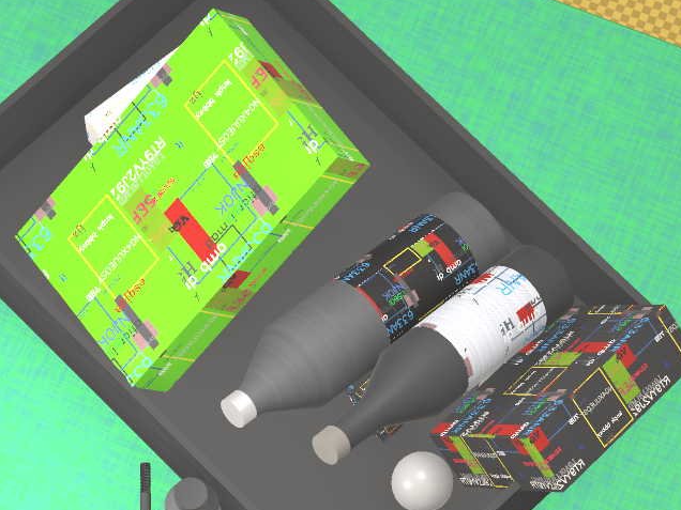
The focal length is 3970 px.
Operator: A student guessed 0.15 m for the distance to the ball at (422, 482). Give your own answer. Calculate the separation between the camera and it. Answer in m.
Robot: 3.62
